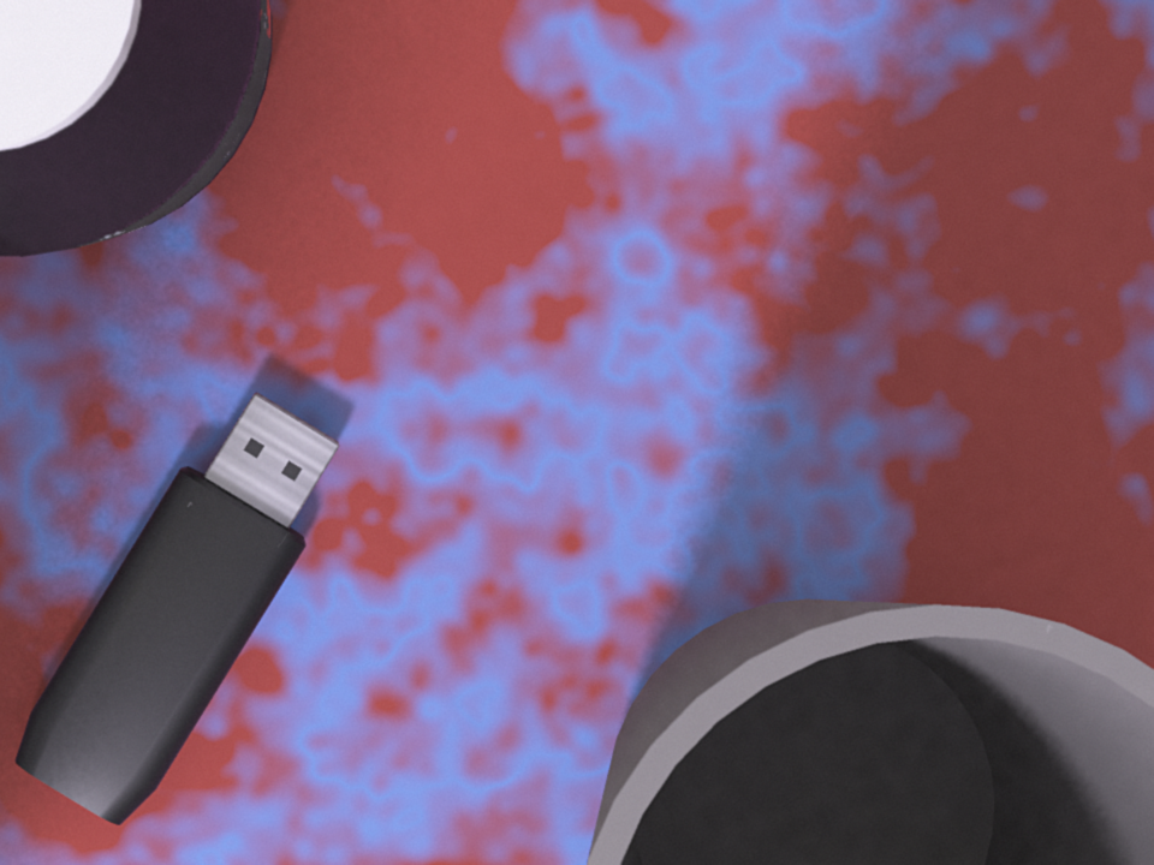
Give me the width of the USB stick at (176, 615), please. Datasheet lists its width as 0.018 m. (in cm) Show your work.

Real span ≈ 1.8 cm (your figure)
No estimate is needed, so the answer is 1.8 cm.
